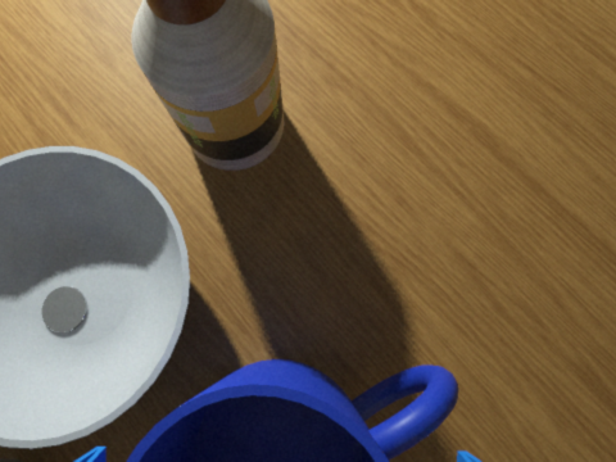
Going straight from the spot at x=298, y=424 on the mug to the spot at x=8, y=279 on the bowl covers 170 millimetres.
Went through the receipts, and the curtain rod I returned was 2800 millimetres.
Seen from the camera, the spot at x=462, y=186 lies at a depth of 244 millimetres.
